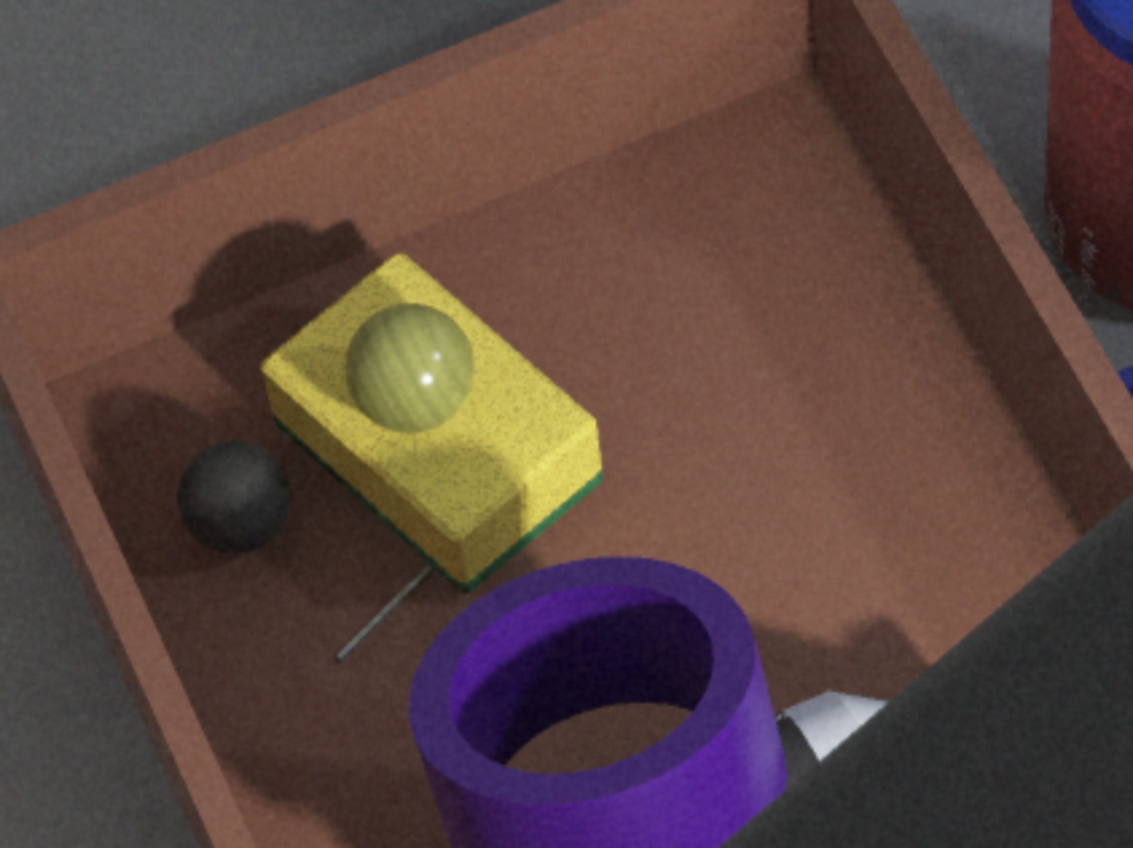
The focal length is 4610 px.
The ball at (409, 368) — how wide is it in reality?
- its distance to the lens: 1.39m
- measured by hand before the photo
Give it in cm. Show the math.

Distance from the camera ≈ 139.0 cm (given)
Opposite edges: (345, 368), (473, 368)
Apparent size = 473 − 345 = 128 px
Physical size = distance from the camera × apparent size / focal length = 139.0 × 128 / 4610 = 3.9 cm
